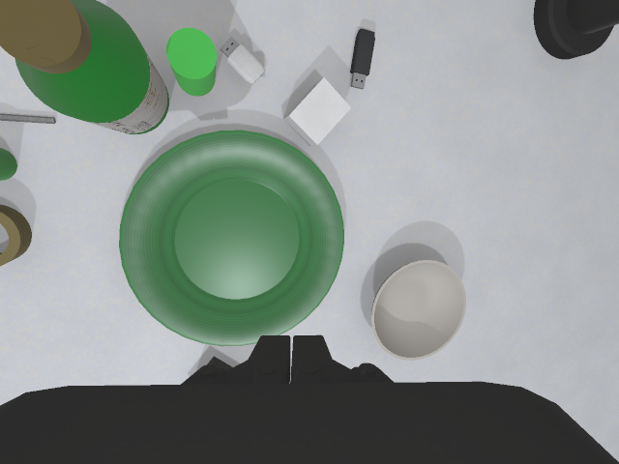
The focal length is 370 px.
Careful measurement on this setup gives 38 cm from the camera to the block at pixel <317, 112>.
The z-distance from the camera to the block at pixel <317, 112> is 38 cm.
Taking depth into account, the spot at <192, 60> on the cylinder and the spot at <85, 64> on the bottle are 11.7 cm apart.
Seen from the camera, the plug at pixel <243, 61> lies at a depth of 37.1 cm.
